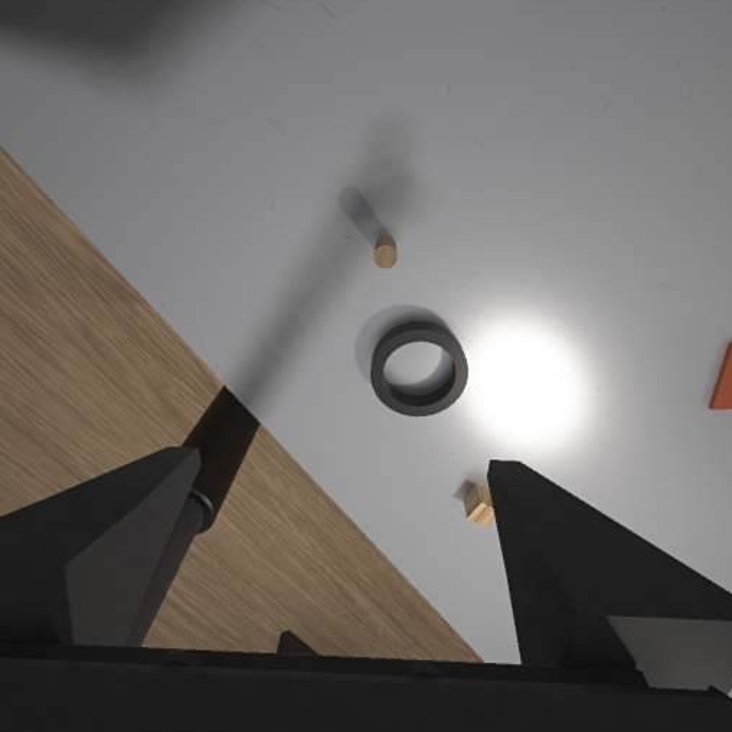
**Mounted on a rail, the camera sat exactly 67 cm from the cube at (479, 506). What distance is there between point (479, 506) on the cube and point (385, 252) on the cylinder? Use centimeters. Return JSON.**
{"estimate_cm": 42.7}

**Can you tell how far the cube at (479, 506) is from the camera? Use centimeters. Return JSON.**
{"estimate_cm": 67}

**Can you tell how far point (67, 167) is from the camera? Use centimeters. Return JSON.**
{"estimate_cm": 51.8}

